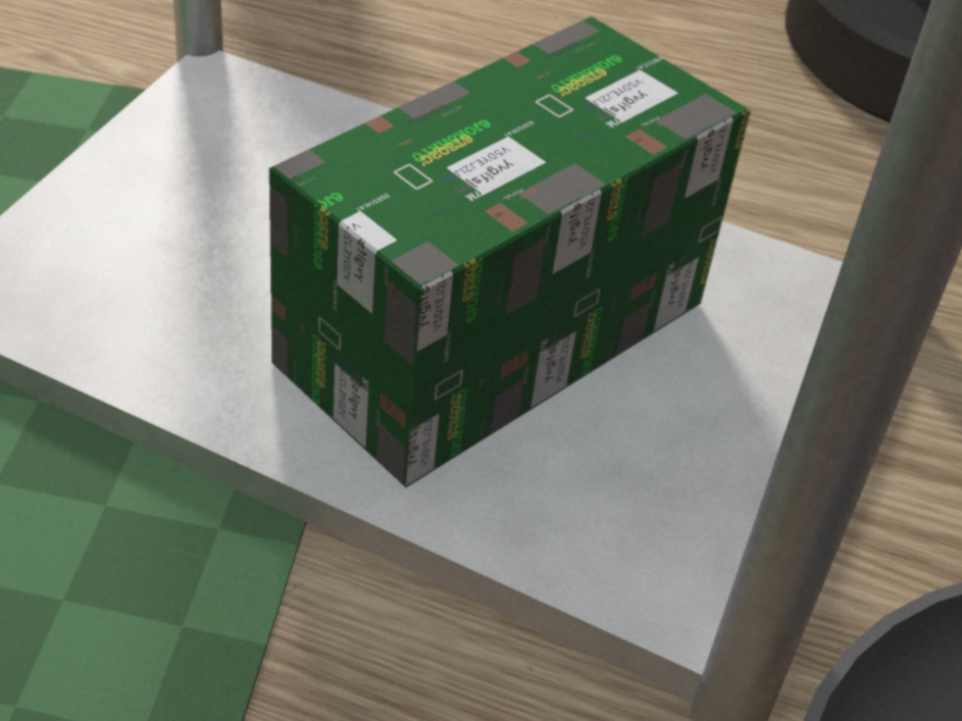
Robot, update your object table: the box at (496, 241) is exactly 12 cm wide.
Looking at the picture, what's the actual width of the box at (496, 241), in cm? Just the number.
12
